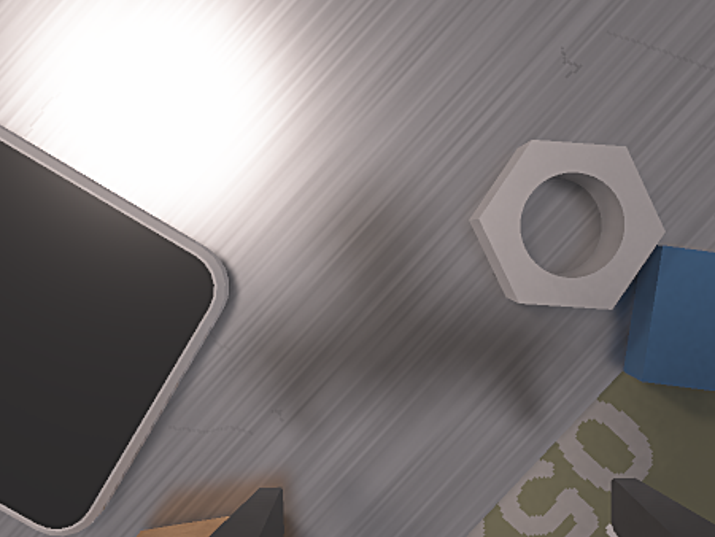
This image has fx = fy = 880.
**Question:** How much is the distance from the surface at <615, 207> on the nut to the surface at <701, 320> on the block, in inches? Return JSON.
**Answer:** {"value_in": 1}

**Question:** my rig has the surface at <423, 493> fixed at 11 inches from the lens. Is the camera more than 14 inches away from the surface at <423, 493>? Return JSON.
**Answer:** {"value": false}

